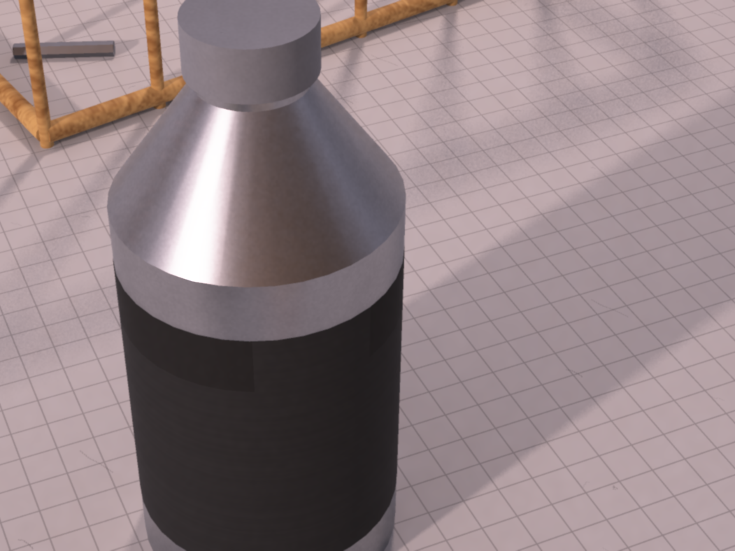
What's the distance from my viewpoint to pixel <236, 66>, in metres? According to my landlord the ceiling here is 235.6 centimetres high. roughly 0.301 m
